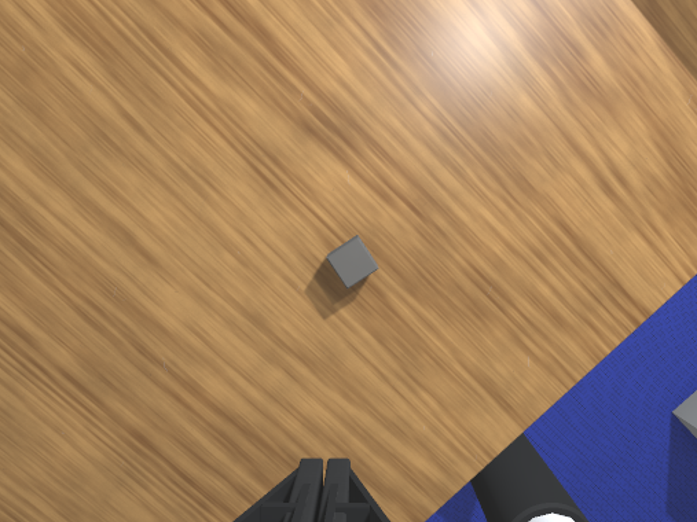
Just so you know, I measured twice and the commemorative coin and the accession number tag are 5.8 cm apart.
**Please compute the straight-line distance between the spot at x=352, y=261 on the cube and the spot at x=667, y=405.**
125.8 cm.

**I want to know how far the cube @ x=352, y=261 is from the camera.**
38.6 cm.

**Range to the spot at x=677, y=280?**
41.8 cm.

